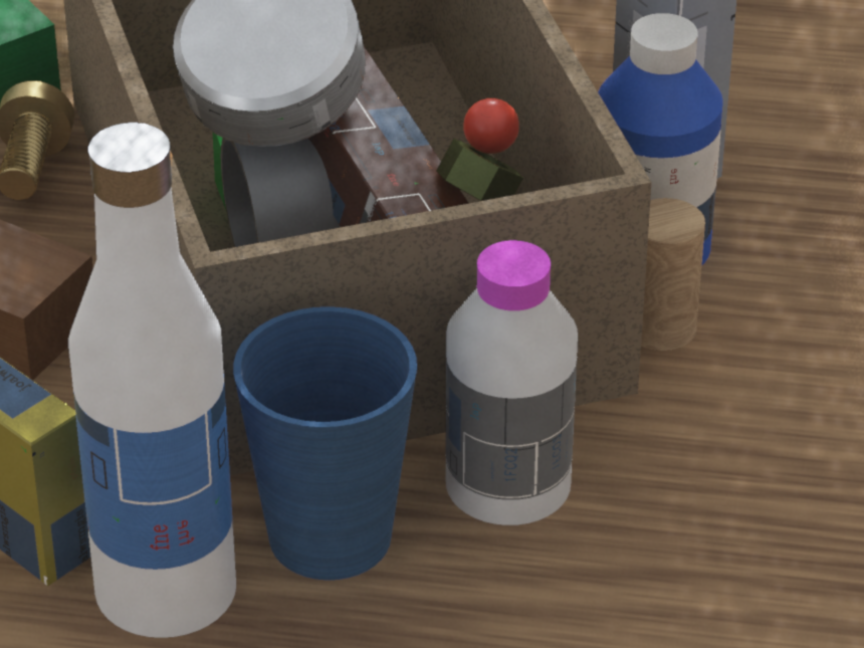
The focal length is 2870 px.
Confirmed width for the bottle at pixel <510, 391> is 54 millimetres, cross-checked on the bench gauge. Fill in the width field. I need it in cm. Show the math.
Actual span ≈ 5.4 cm (from the question)
Answer: 5.4 cm
